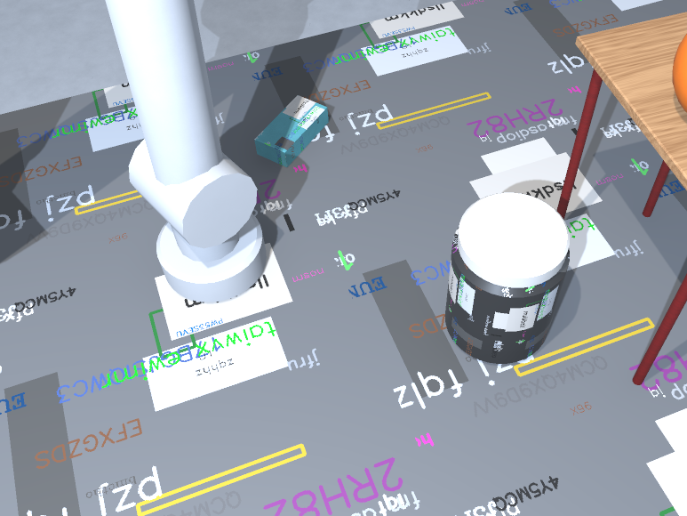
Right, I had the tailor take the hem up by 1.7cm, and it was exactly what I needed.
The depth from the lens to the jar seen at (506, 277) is 52cm.
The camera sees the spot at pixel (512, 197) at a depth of 56cm.
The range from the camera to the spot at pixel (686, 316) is 62.8cm.
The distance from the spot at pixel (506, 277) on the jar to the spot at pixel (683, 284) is 11.2cm.
